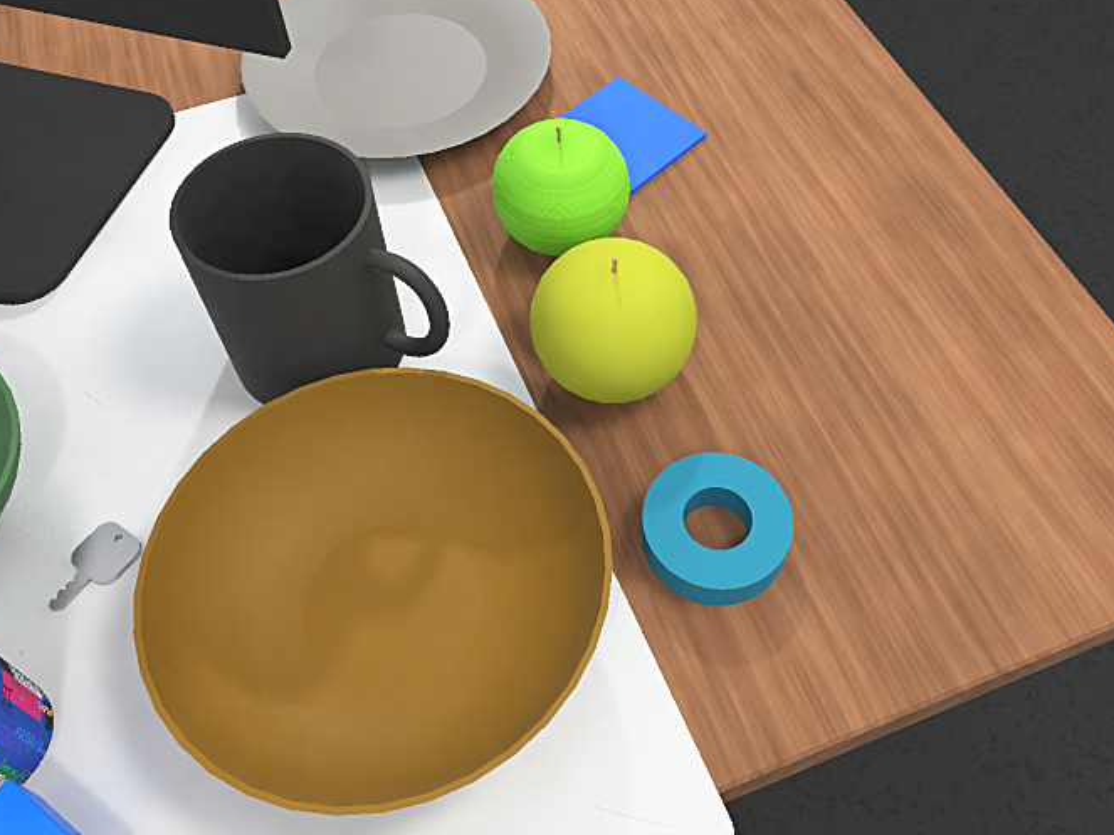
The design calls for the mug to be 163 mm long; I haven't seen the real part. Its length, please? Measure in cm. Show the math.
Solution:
Distance from the camera ≈ 52.1 cm
Edge pixels: (247, 140), (356, 371)
Size in the image = √((356 − 247)² + (371 − 140)²) = 255 px
Focal length ≈ 1080 px
Actual size = distance from the camera × size in the image ÷ focal length = 52.1 × 255 ÷ 1080 = 12.3 cm
